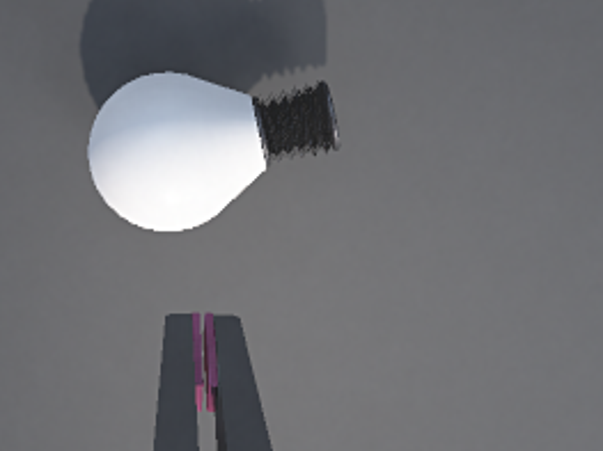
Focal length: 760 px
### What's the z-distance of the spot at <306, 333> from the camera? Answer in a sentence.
It's 0.36m away.

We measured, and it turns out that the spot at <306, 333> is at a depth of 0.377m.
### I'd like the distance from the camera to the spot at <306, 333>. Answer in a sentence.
The depth is 0.377m.

